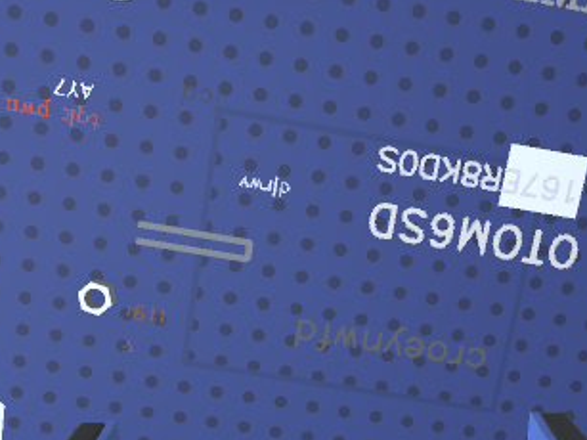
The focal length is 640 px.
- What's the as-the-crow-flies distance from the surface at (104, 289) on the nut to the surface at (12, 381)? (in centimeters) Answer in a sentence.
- Going straight from the surface at (104, 289) on the nut to the surface at (12, 381) covers 6.3 centimeters.
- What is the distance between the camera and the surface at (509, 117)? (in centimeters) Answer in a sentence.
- The distance between the lens and the surface at (509, 117) is 26.9 centimeters.
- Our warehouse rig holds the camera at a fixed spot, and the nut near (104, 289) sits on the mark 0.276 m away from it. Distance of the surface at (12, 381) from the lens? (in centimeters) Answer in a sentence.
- The distance between the lens and the surface at (12, 381) is 28.9 centimeters.
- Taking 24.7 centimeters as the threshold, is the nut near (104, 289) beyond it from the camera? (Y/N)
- Y
